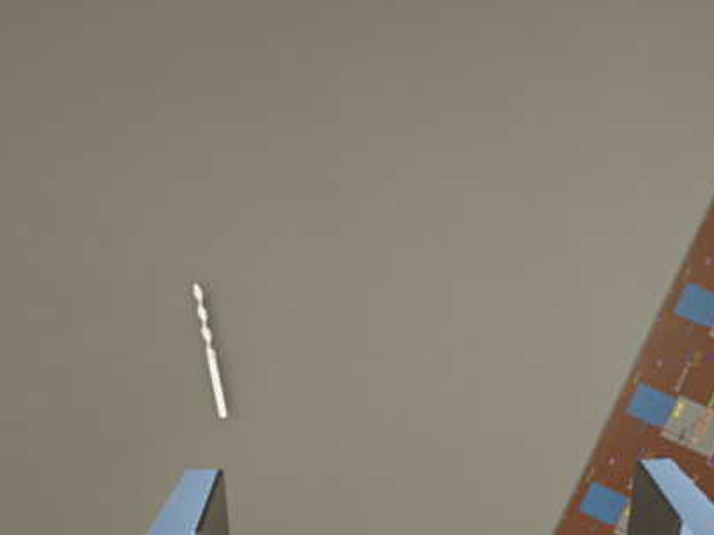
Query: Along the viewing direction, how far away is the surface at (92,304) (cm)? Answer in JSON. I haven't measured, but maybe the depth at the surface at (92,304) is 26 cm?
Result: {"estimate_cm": 36.1}
